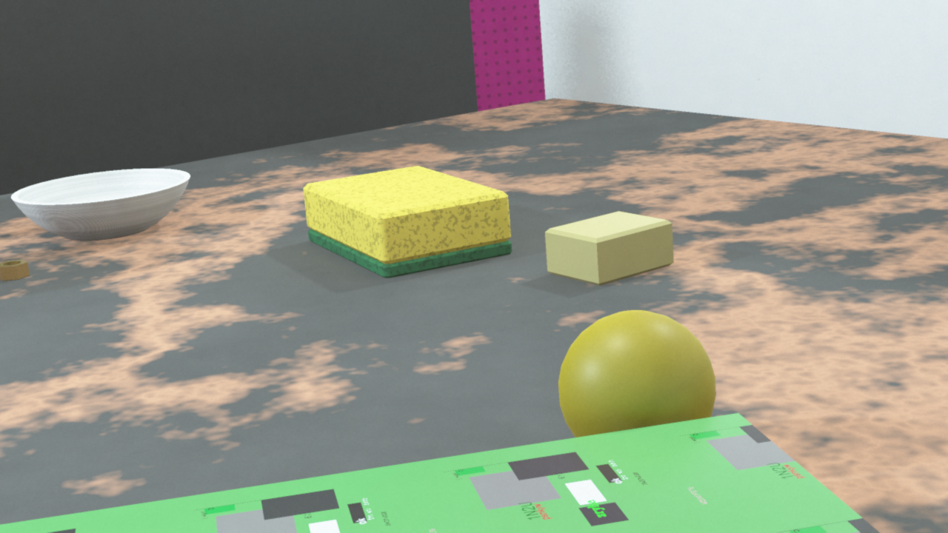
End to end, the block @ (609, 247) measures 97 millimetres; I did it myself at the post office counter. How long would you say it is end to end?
97 millimetres
